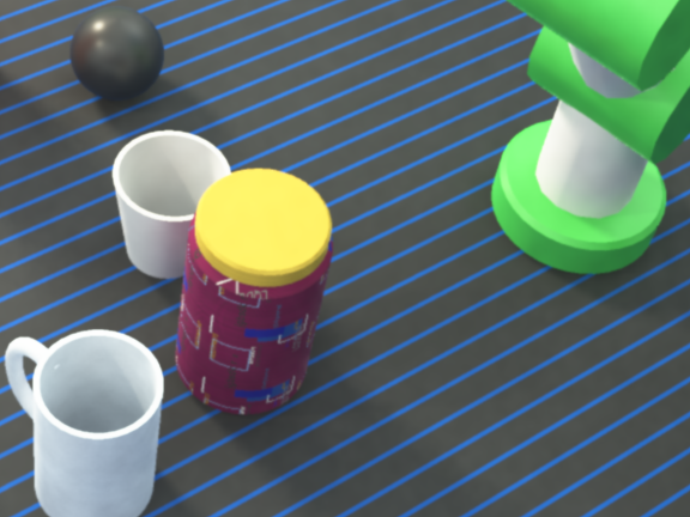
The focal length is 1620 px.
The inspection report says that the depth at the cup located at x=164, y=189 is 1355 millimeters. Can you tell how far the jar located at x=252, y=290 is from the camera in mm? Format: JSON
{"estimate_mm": 1143}

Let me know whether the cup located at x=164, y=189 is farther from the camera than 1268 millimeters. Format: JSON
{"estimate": true}

